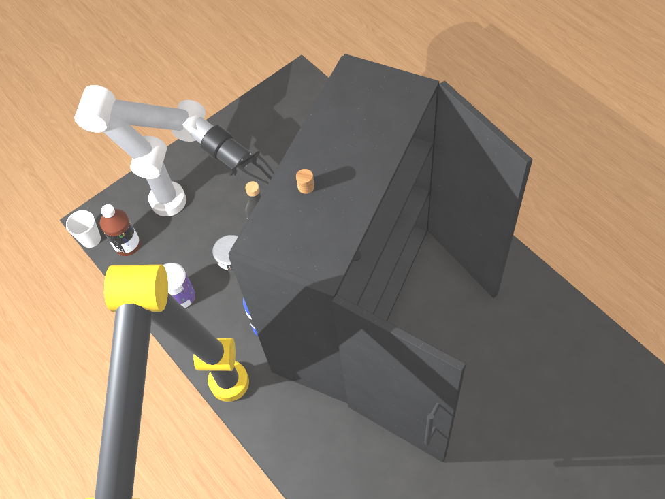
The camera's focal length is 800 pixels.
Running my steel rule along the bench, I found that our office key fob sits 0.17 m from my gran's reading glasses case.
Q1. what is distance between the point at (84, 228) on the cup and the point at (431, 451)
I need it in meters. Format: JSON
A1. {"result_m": 1.03}

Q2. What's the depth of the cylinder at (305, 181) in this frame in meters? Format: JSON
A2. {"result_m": 1.37}

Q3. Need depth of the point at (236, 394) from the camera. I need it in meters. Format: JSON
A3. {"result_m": 1.77}

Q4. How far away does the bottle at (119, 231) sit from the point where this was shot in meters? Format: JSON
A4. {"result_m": 1.91}

